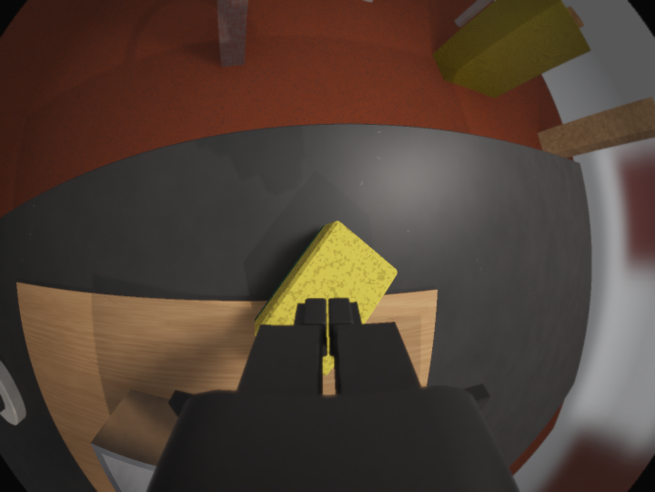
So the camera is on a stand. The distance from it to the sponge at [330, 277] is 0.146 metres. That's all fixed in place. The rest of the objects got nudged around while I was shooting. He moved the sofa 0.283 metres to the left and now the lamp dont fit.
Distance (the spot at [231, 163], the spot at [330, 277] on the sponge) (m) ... 0.109
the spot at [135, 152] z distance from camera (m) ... 0.76
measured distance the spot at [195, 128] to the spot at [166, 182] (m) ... 0.945
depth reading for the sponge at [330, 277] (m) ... 0.146
